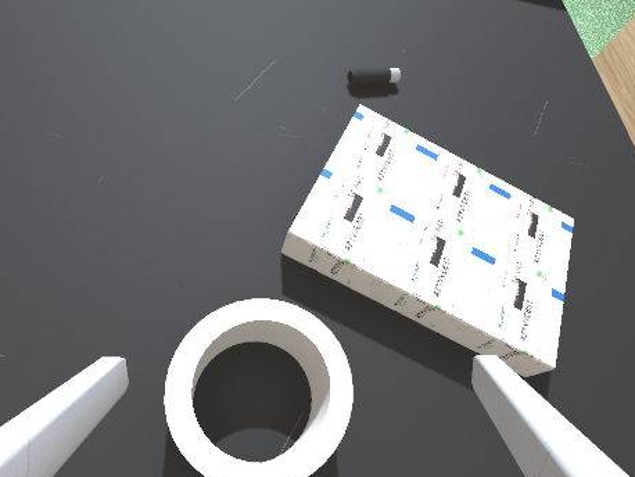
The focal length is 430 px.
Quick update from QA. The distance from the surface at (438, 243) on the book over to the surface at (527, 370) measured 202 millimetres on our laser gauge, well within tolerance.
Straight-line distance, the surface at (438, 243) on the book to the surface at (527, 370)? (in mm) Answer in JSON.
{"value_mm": 202}
